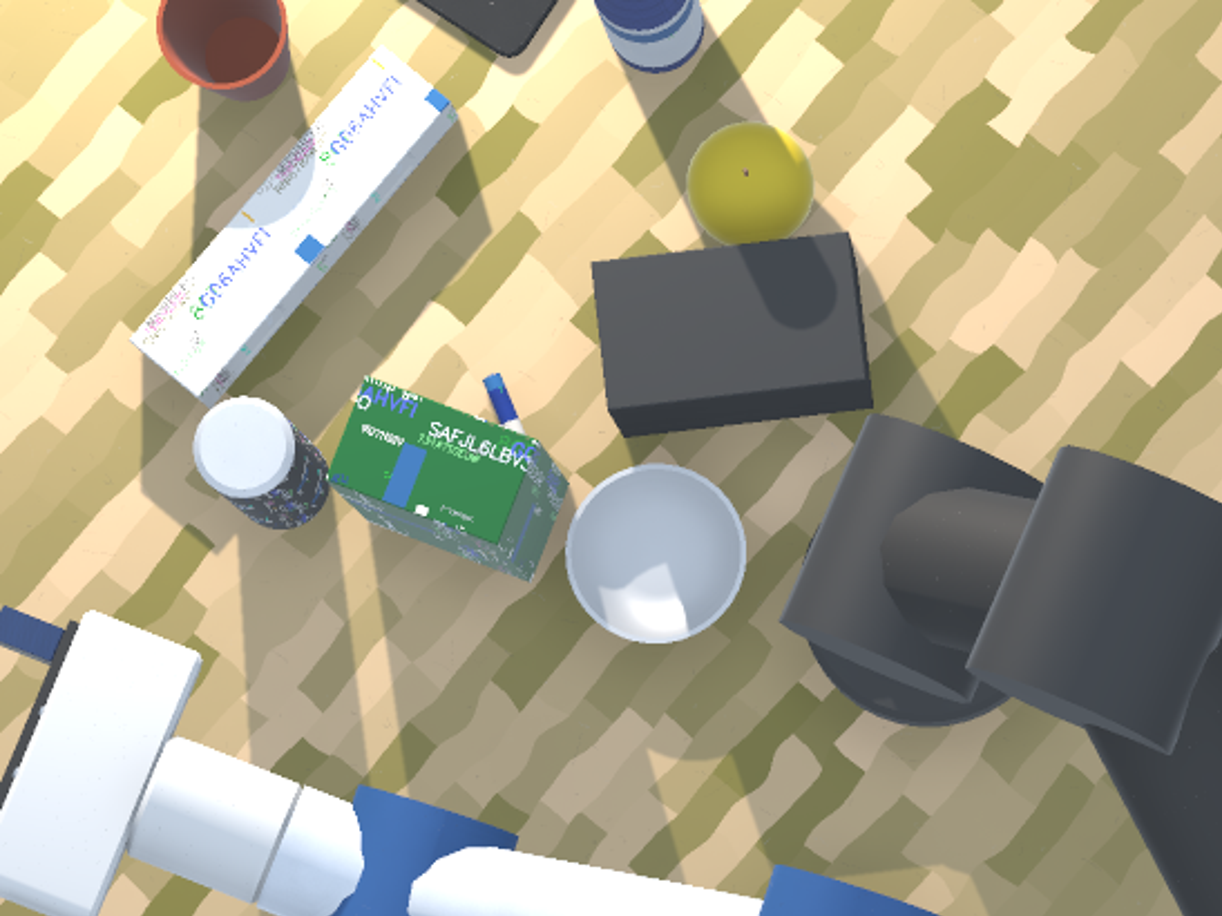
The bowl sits 2.81 meters from the camera.
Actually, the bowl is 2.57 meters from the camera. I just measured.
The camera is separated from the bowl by 2.57 meters.
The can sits 2.45 meters from the camera.
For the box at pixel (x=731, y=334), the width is 0.13 meters.
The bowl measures 0.09 meters across.
